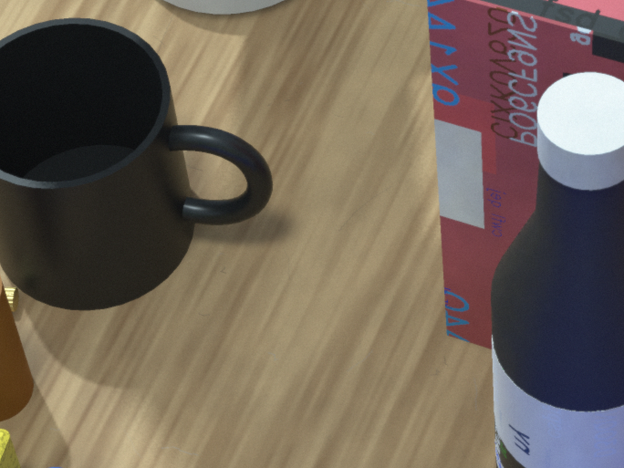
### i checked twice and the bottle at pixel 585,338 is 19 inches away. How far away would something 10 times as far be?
190 inches.

